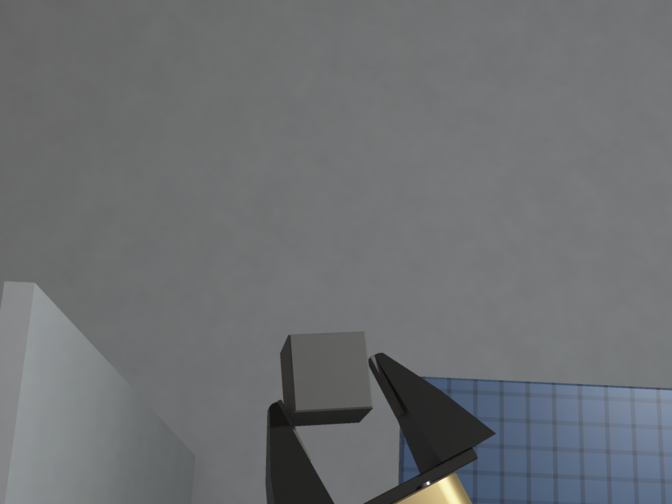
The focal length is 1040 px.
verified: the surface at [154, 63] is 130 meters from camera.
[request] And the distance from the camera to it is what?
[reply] That 130 meters doesn't fit this picture. I'd estimate 1.821 meters.
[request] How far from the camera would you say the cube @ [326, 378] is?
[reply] 0.477 meters
